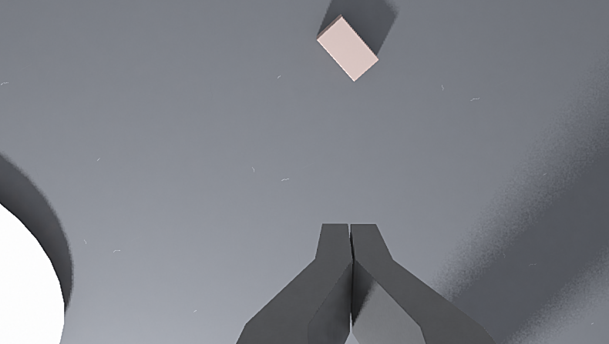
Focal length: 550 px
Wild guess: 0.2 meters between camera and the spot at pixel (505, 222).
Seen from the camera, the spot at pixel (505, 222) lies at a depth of 0.47 meters.
